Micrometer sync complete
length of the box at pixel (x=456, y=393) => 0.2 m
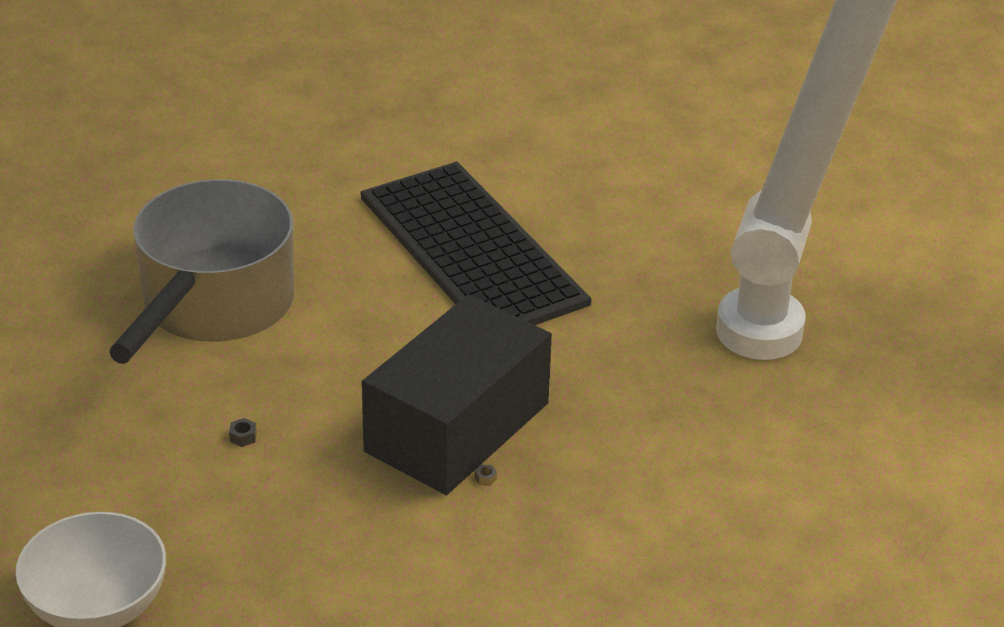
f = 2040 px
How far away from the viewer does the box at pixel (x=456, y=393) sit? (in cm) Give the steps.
True span = 20.0 cm, as given
Endpoints: (380, 459), (530, 323)
Span in the image = sqrt((530 - 380)^2 + (459 - 323)^2) = 202 px
Distance = focal length * true span / span in the image = 2040 * 20.0 / 202 = 202.0 cm
